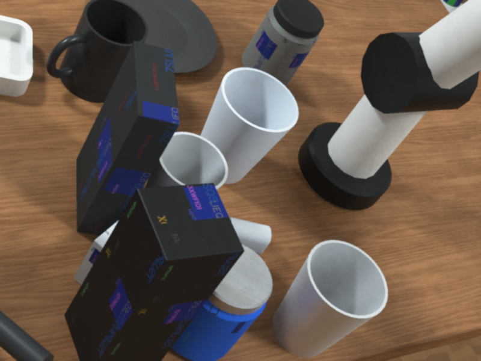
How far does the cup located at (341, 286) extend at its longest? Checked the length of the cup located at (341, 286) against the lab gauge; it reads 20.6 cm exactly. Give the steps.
Actual size = 20.6 cm, as given
No estimate is needed, so the answer is 20.6 cm.
